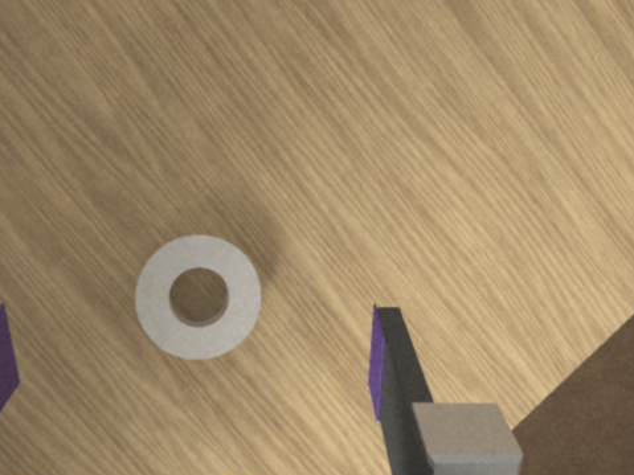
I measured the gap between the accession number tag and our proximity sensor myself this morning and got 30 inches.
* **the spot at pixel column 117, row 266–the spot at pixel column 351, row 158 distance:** 5.8 inches
